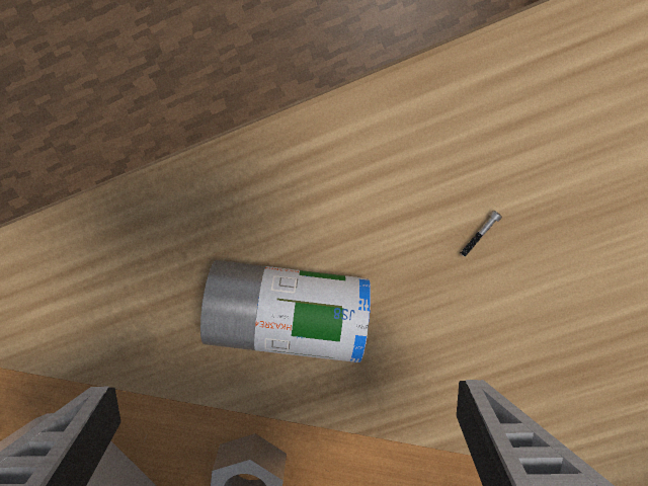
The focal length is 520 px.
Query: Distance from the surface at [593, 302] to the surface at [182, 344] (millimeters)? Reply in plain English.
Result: Straight line: 177 mm.
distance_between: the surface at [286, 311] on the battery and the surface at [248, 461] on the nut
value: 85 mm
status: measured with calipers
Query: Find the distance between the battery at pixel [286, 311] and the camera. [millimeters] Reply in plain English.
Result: 186 mm.
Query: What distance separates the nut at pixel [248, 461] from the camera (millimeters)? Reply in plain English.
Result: It's 228 mm away.
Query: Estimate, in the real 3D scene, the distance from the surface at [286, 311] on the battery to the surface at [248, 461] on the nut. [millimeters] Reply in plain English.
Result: I'll go with the given 85 mm.
